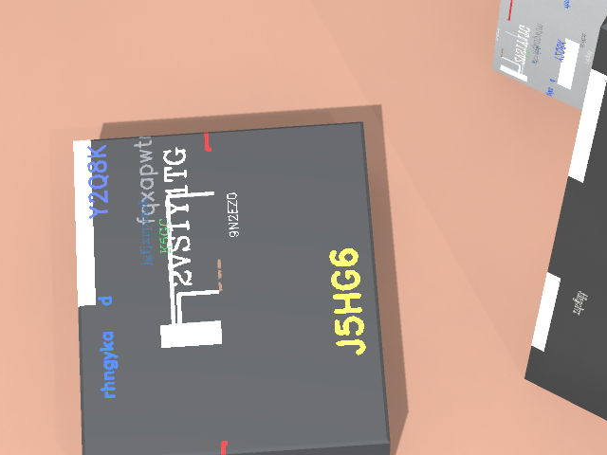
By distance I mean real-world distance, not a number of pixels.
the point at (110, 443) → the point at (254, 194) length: 72 millimetres.
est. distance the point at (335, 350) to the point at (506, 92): 100 millimetres.
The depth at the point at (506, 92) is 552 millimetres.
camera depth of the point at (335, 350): 497 millimetres.
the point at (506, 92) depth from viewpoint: 552 millimetres.
